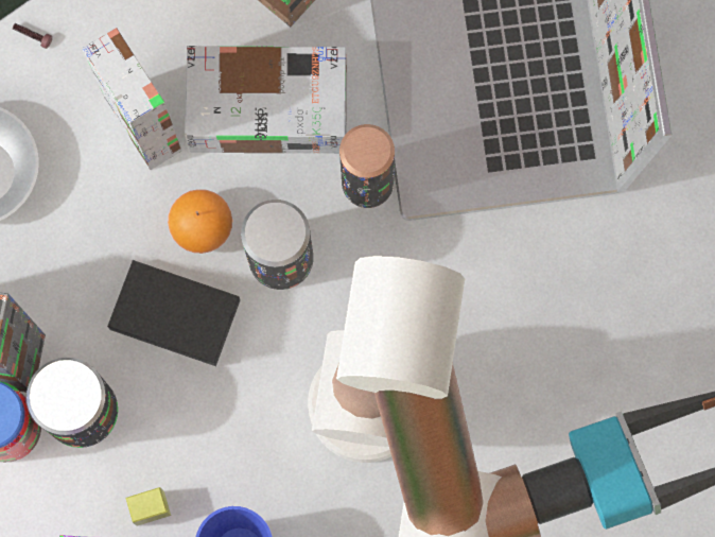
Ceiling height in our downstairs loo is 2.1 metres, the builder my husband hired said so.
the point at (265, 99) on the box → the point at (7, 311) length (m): 0.4
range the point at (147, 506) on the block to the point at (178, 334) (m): 0.2
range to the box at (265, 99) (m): 2.1
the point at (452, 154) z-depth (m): 2.1
